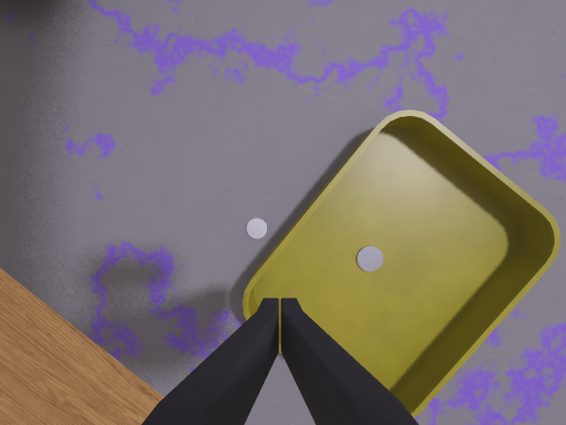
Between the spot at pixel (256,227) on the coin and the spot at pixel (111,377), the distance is 1283 mm.
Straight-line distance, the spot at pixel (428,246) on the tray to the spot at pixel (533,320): 119 mm.
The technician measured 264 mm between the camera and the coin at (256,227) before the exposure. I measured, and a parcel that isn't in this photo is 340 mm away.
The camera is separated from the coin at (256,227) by 264 mm.
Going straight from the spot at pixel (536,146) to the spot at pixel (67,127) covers 430 mm.
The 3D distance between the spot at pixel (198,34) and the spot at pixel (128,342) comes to 296 mm.
